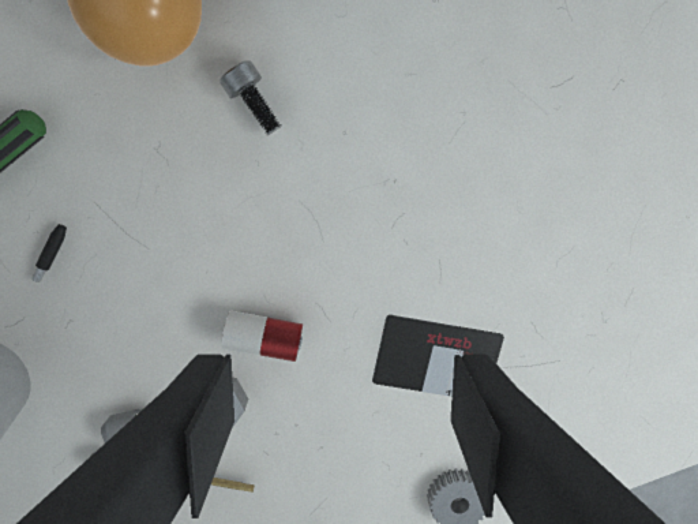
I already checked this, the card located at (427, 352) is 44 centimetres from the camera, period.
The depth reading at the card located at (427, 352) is 44 centimetres.
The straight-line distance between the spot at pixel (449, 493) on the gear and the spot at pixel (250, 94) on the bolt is 37.6 centimetres.
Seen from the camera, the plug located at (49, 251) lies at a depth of 39.8 centimetres.
